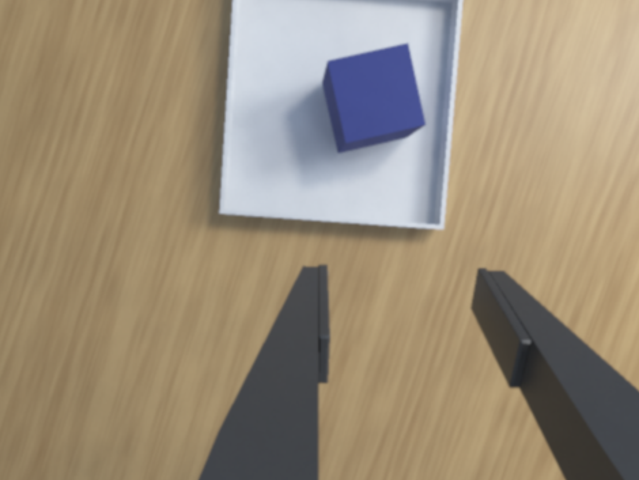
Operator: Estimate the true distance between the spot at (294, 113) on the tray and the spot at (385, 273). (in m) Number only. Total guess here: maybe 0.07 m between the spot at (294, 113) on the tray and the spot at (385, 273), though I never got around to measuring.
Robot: 0.096
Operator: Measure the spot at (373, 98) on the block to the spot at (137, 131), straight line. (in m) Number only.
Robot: 0.122
